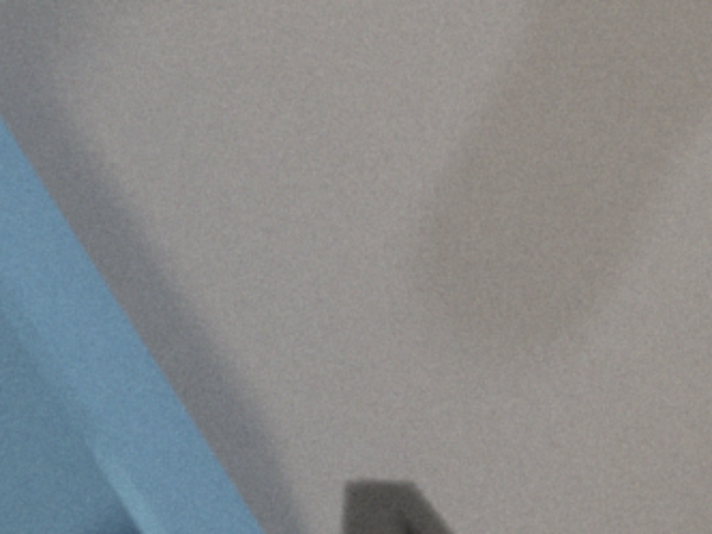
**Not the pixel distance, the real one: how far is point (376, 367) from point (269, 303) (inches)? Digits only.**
0.9

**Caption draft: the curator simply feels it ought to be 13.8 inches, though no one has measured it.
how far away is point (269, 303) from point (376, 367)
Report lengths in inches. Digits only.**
0.9

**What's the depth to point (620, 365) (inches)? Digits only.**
8.2

